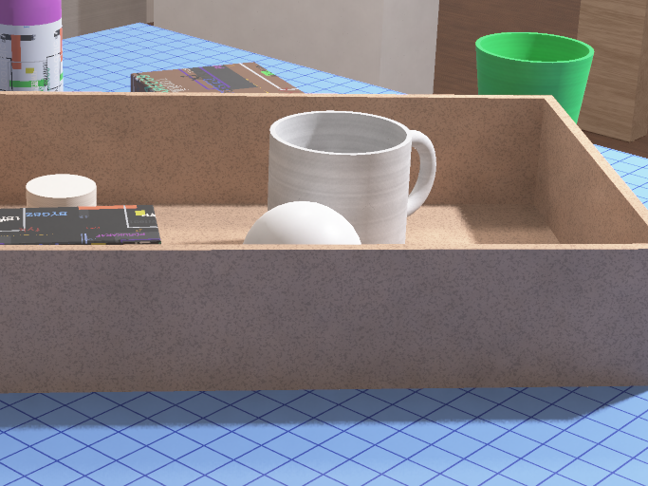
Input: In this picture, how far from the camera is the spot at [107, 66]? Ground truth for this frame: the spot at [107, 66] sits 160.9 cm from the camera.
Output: 160.9 cm.
